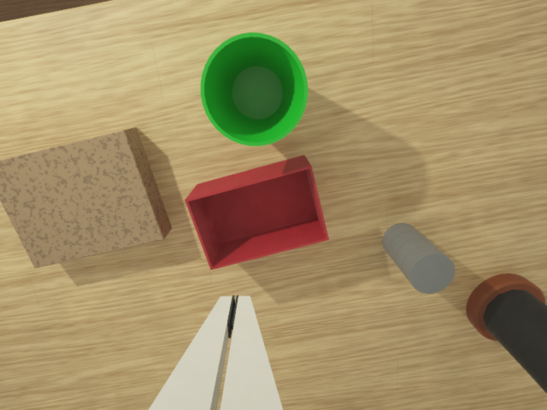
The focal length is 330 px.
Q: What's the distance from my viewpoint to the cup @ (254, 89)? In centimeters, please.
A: 34.4 cm
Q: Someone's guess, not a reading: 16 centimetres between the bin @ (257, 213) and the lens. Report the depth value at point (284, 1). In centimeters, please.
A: 32.4 cm
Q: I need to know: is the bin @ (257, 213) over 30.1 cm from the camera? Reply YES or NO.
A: YES
